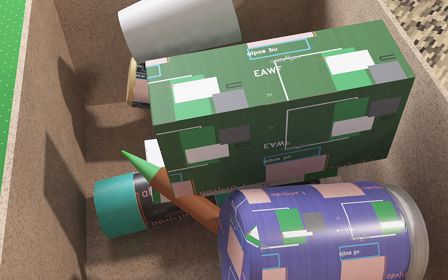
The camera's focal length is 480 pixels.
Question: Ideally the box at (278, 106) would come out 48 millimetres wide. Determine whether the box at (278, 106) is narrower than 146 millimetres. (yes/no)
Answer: yes

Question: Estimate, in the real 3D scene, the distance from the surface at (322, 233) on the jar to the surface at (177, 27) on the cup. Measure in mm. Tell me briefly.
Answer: Somewhere around 229 millimetres.

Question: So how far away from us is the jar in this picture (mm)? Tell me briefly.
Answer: About 297 millimetres.

